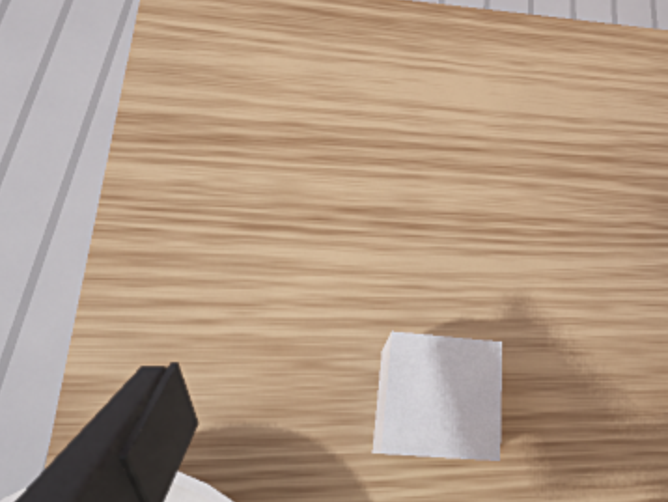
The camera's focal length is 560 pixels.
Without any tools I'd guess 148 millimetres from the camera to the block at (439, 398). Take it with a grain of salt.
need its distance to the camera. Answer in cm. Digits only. 17.2
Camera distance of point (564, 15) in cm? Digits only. 26.8
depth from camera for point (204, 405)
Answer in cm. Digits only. 20.7
